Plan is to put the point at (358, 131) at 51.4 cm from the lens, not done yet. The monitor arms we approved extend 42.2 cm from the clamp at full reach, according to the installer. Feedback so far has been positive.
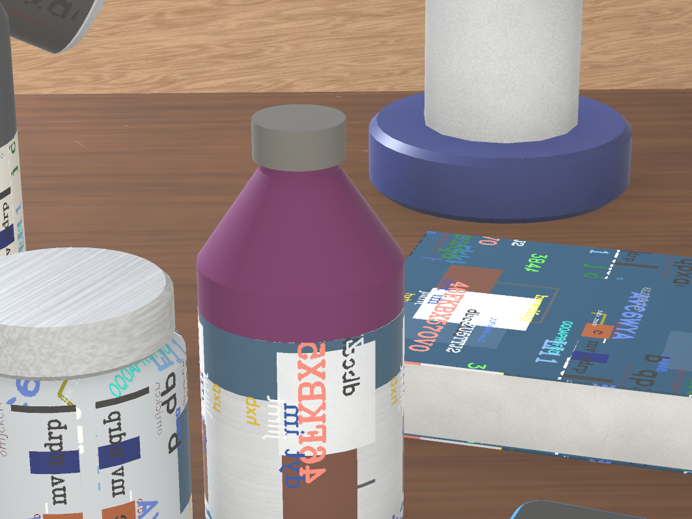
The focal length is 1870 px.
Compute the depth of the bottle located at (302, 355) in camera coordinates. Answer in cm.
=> 58.3
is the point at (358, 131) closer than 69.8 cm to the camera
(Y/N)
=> N
